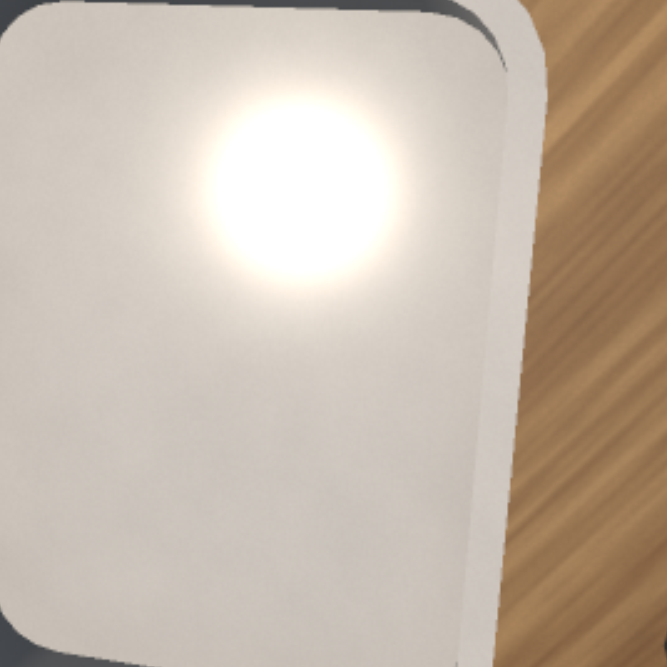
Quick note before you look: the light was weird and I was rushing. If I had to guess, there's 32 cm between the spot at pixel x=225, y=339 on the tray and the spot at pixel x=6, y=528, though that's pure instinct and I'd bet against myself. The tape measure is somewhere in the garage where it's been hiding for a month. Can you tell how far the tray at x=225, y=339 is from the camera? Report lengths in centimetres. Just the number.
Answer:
17.3
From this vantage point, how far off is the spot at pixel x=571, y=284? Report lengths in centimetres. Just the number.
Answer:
16
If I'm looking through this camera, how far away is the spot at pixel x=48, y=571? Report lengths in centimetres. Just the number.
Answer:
18.9
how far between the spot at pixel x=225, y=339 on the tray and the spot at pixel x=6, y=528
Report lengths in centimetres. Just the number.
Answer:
6.5
